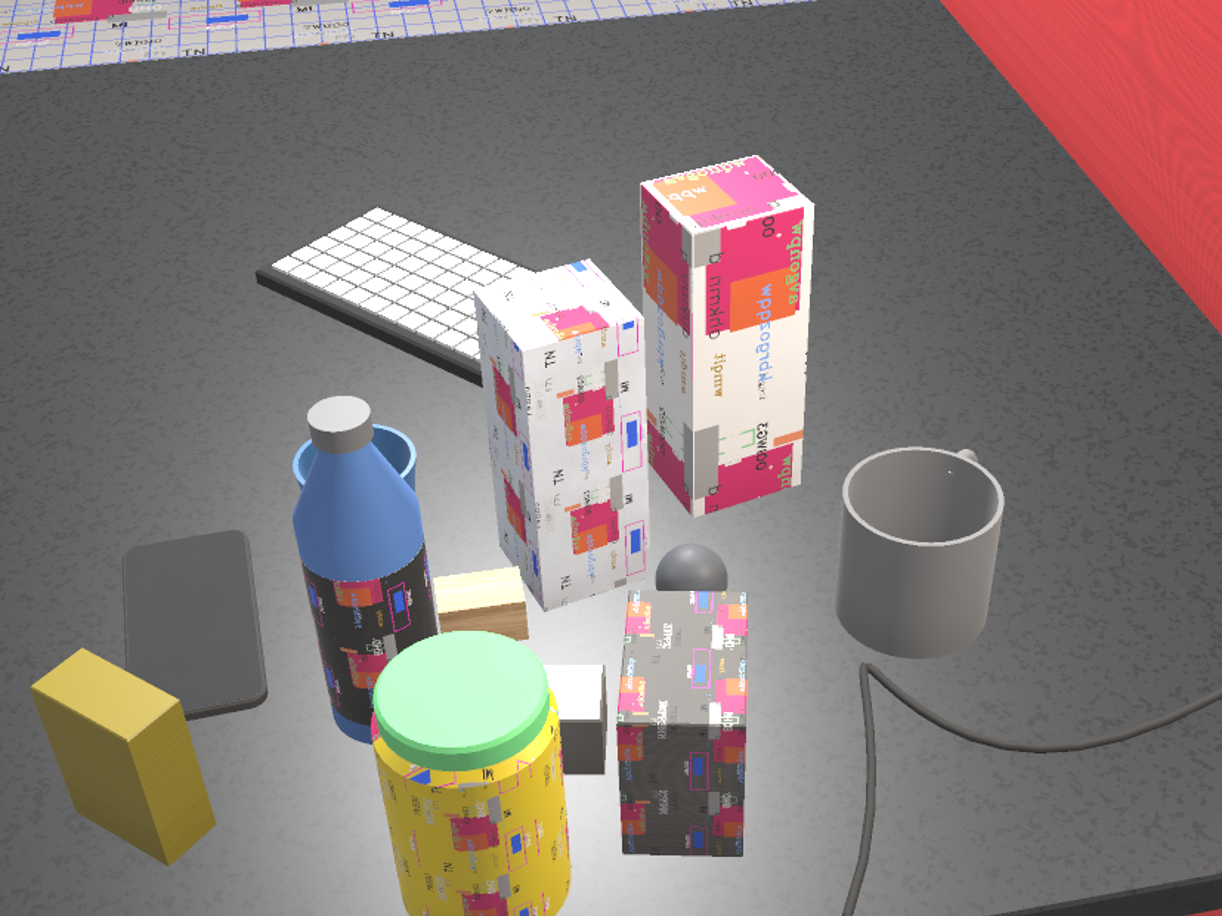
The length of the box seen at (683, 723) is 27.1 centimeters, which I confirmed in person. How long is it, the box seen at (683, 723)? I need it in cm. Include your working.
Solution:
Real size ≈ 27.1 cm (your figure)
Answer: 27.1 cm
